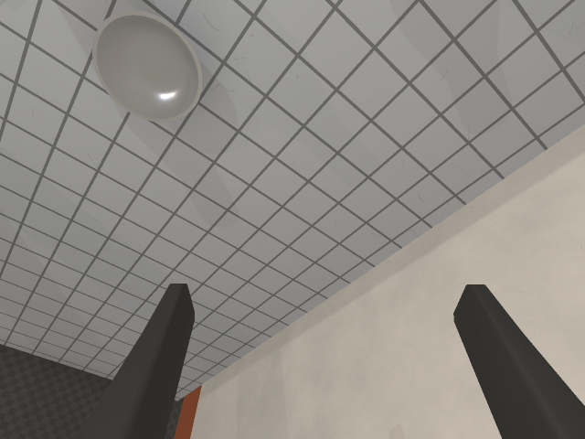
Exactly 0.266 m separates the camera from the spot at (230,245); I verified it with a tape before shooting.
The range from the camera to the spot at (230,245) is 0.266 m.
